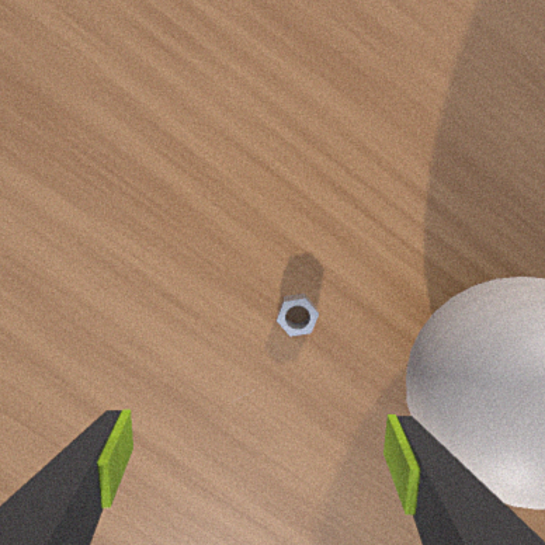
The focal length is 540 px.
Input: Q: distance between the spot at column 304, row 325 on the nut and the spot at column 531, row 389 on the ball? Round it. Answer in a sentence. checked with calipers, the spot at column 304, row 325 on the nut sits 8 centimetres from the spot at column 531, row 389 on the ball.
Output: From the spot at column 304, row 325 on the nut to the spot at column 531, row 389 on the ball it is 8 centimetres.
